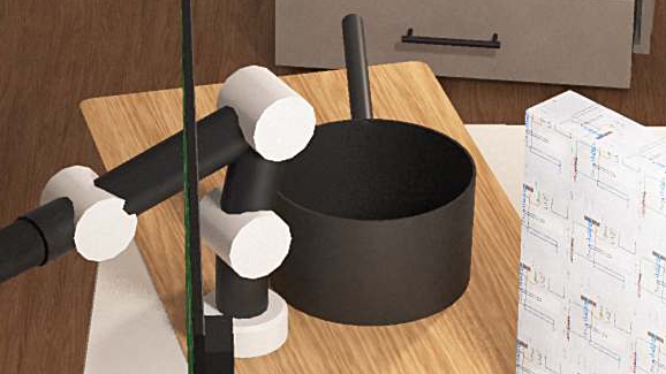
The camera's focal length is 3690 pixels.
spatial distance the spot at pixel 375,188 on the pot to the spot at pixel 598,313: 0.44m.
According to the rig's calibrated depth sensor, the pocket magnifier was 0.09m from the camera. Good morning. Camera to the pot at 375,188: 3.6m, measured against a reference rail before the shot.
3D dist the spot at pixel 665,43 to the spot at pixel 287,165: 2.25m.
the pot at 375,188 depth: 3.6m.
